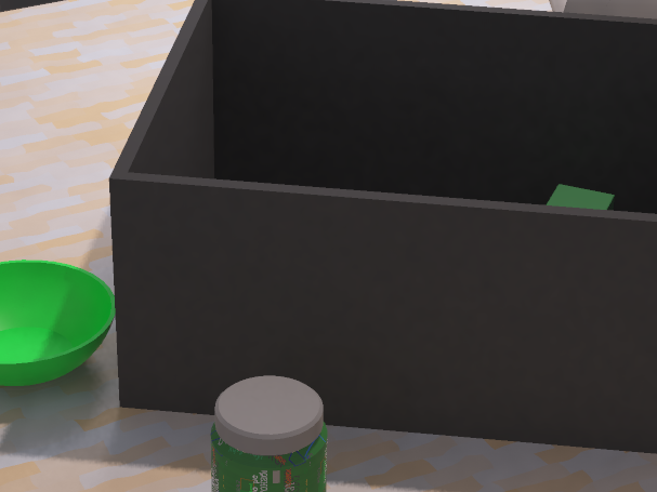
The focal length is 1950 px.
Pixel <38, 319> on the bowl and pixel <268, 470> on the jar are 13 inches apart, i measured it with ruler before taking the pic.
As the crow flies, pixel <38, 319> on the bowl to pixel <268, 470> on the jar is 13 inches.
